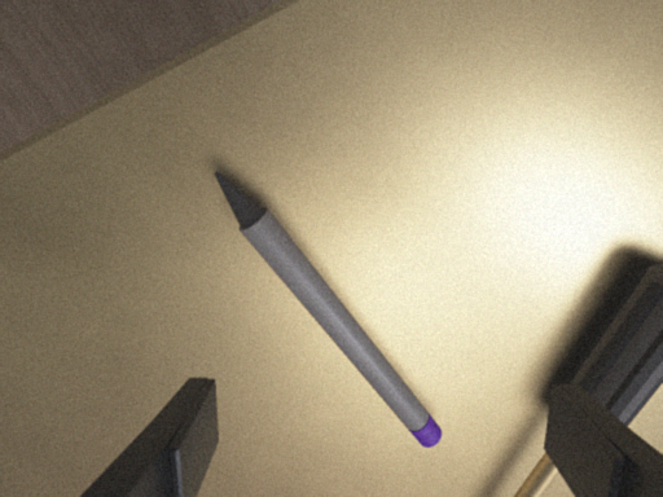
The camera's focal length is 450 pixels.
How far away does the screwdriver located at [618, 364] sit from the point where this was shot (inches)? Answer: 6.1 inches.
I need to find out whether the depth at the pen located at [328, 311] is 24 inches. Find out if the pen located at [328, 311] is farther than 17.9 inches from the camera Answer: No.
